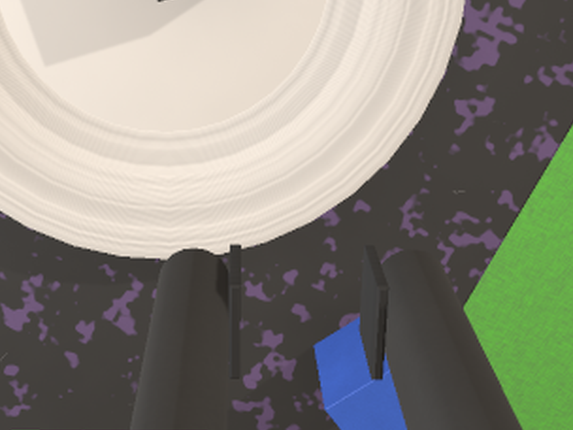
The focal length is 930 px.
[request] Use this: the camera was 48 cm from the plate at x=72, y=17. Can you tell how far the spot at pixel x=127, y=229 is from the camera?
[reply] Approx. 50.2 cm.
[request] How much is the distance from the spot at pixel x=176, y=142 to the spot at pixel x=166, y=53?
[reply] Approx. 4.9 cm.
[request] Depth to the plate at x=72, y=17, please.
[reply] 48 cm.
